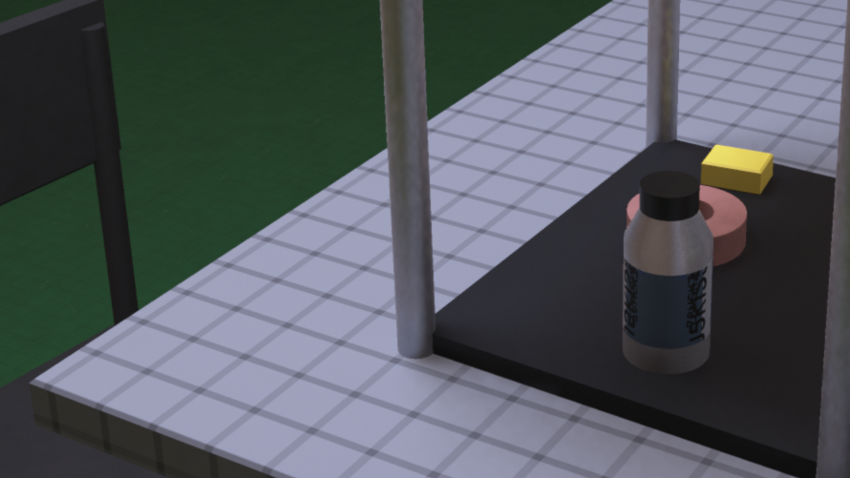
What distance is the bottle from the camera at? 800 mm
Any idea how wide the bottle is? 44 mm
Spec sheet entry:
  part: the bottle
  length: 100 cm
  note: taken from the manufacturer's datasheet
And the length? Roughly 104 mm. The 100 cm figure must have the wrong number or unit.
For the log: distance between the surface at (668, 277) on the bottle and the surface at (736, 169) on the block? 215 mm
